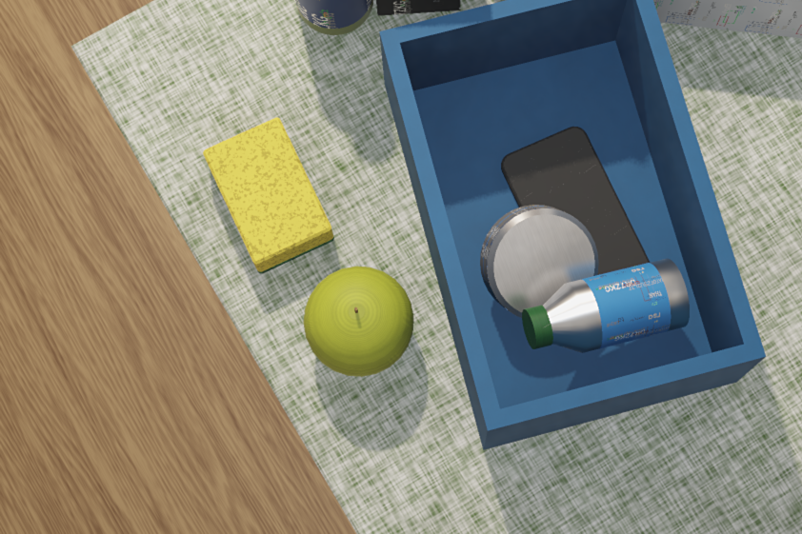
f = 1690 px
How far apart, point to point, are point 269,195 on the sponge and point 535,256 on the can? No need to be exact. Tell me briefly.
The distance from point 269,195 on the sponge to point 535,256 on the can is 0.2 m.
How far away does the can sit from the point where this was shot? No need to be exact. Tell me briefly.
Seen from the camera, the can lies at a depth of 1.2 m.
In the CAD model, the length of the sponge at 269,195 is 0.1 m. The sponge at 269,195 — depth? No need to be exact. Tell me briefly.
Along the camera's viewing axis, the sponge at 269,195 is 1.2 m out.
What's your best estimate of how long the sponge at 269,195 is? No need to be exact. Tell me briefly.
The true length of the sponge at 269,195, not its pixel size, is 0.1 m.
